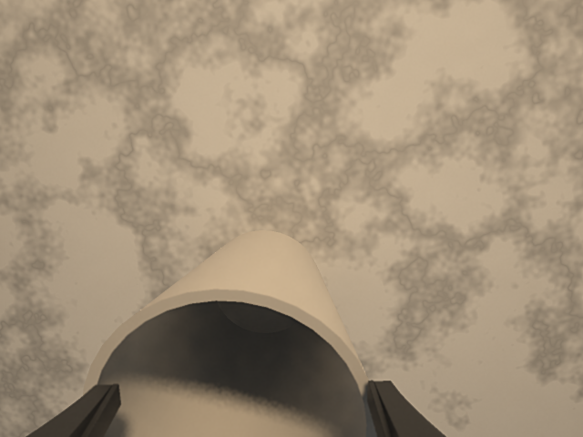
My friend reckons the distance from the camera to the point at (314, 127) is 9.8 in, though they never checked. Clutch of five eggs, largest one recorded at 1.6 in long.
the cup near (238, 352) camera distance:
7.6 in
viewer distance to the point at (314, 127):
7.5 in
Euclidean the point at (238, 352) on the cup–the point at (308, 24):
5.8 in
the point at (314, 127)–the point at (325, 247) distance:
2.2 in
